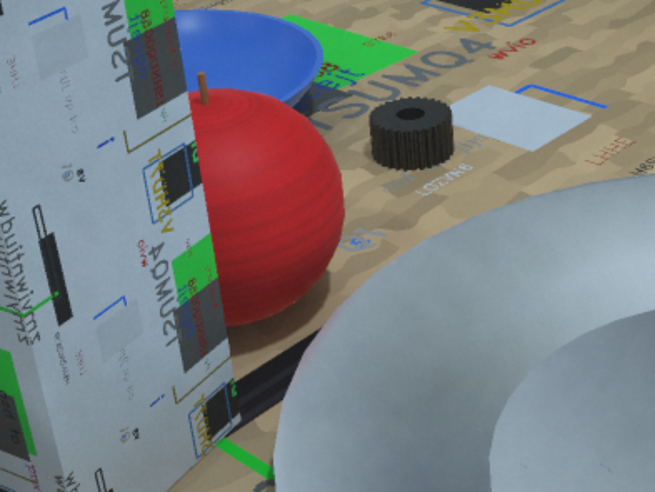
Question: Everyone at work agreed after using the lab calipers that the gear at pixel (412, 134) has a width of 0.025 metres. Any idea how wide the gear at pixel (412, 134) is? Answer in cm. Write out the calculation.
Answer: True size = 2.5 cm (from the question)
No estimate is needed, so the answer is 2.5 cm.
